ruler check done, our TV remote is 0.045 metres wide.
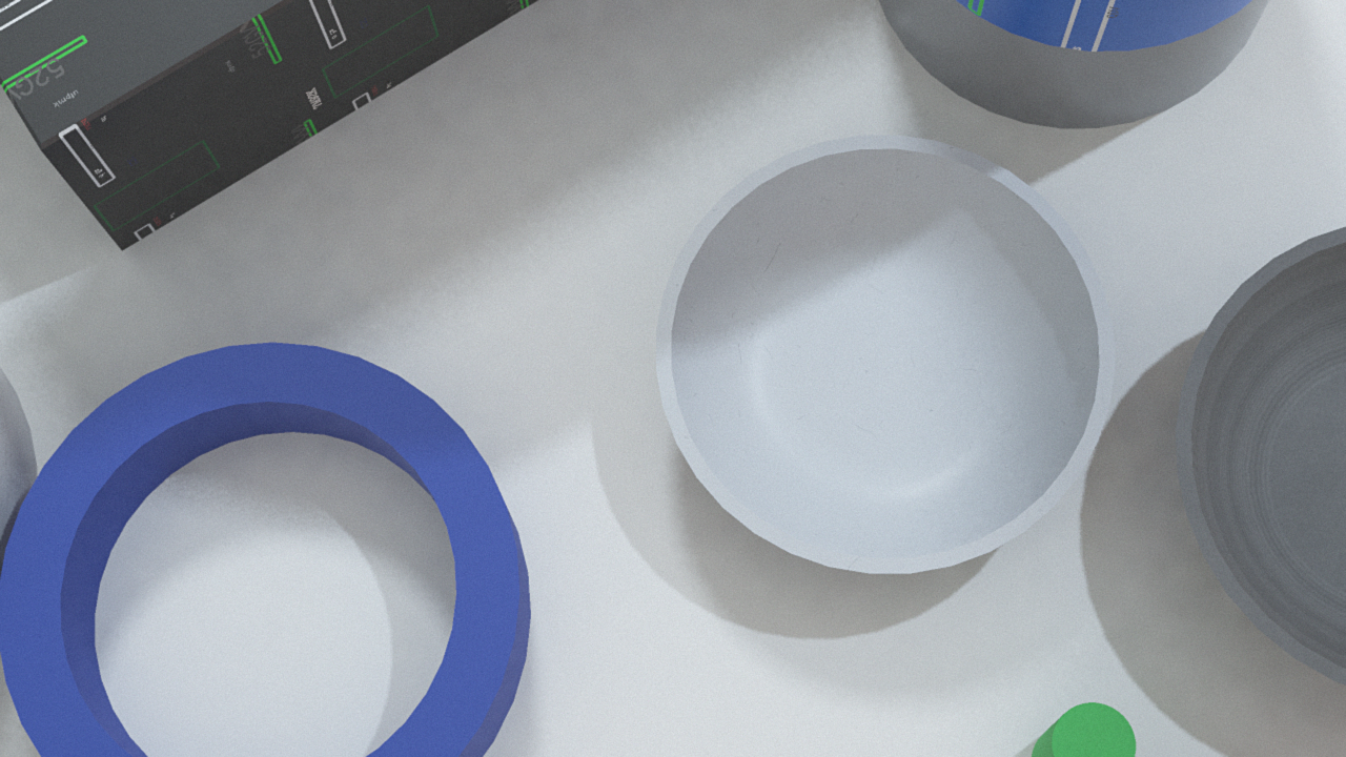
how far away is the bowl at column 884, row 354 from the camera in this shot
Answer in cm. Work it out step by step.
Real size ≈ 8.9 cm
Edge pixels: (656, 354), (1114, 354)
Apparent size = 1114 - 656 = 458 px
Focal length ≈ 2270 px
Depth = focal length × real size / apparent size = 2270 × 8.9 / 458 = 44.1 cm
